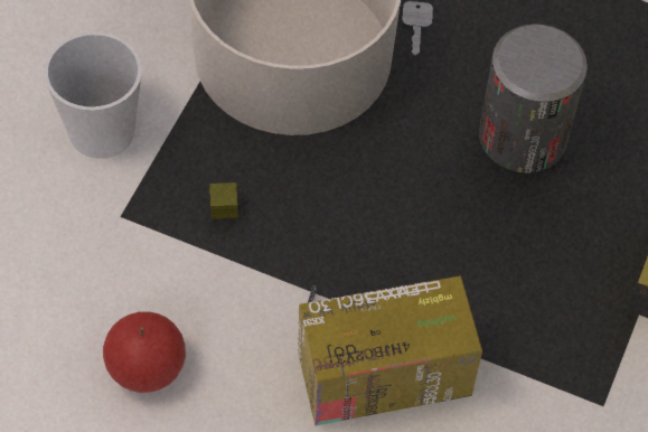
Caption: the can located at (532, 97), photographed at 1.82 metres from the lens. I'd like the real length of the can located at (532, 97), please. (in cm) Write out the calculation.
Distance from the camera = 182.0 cm (given)
Endpoints: (517, 172), (547, 26)
Apparent size = sqrt((547 - 517)^2 + (172 - 26)^2) = 149 px
Focal length: about 1760 px
Actual size = distance from the camera * apparent size / focal length = 182.0 * 149 / 1760 = 15.4 cm
